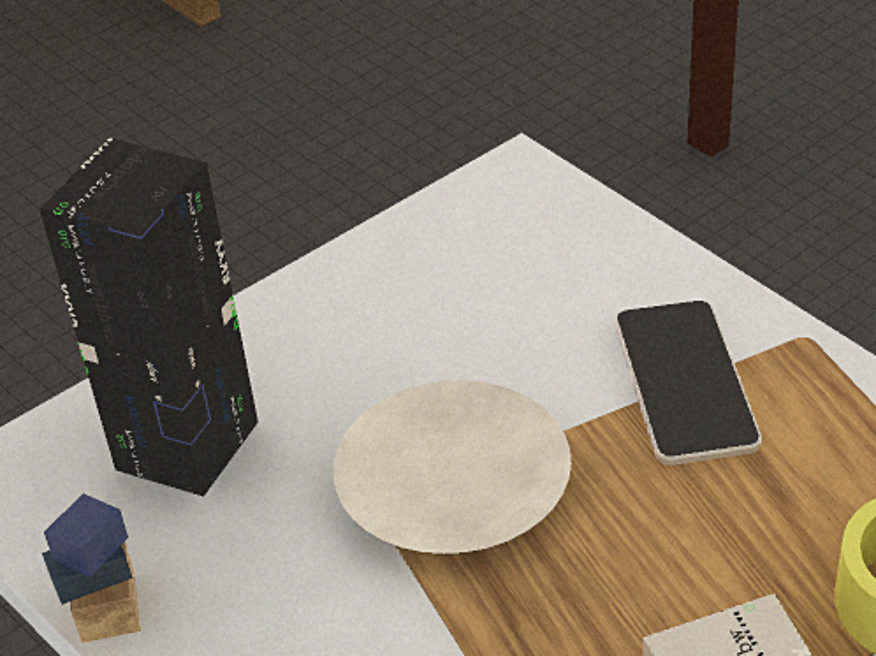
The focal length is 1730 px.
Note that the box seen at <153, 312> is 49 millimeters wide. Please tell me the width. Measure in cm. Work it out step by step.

Physical span ≈ 4.9 cm (as stated)
So the width is 4.9 cm.
